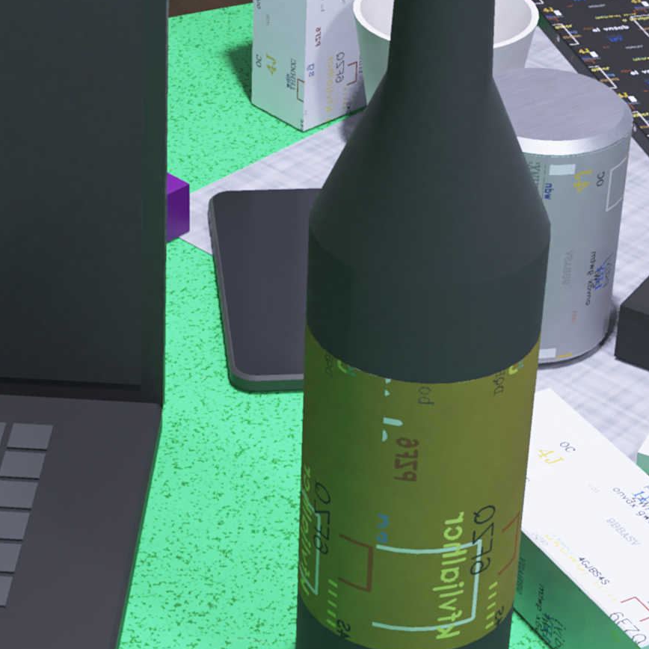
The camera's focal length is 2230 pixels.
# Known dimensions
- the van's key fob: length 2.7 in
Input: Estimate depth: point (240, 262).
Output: Around 39.8 in
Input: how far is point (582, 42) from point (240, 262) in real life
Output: Around 11.6 in
